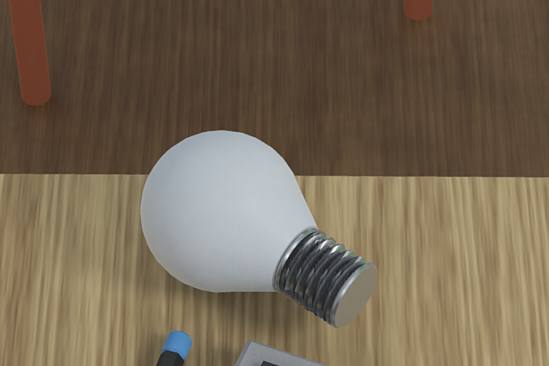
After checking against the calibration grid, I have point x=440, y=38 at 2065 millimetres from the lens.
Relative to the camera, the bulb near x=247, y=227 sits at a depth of 719 millimetres.
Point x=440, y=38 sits 2065 millimetres from the camera.
